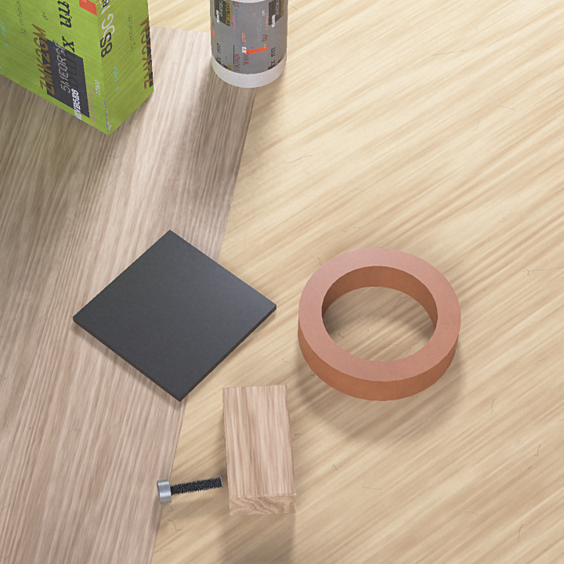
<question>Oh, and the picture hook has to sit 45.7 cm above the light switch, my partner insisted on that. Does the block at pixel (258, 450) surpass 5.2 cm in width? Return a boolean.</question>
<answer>false</answer>
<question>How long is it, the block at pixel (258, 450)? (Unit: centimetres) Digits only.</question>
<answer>8.3</answer>
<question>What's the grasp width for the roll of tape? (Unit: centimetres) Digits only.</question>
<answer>10.5</answer>
